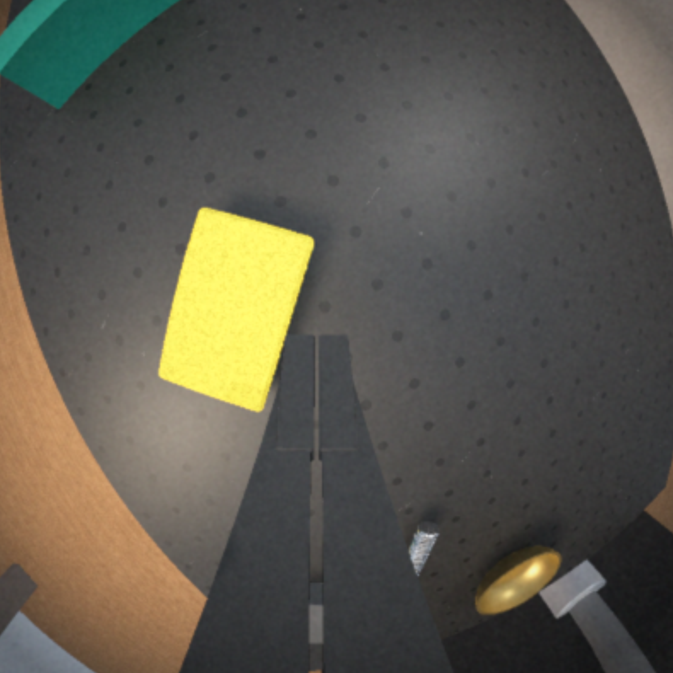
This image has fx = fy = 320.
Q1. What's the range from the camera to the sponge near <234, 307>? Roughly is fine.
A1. roughly 0.14 m

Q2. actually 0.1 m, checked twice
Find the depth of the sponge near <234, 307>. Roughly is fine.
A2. 0.1 m

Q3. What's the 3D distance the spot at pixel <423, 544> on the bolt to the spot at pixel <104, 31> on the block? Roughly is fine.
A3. roughly 0.29 m

